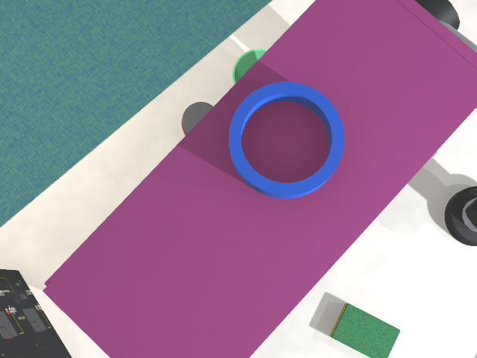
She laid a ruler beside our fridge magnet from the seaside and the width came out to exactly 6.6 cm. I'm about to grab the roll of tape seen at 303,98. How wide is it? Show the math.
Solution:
Distance from the camera ≈ 60.0 cm
Endpoints: (229, 140), (343, 140)
Apparent size = 343 − 229 = 114 px
Focal length ≈ 720 px
Physical size = distance from the camera × apparent size / focal length = 60.0 × 114 / 720 = 9.5 cm
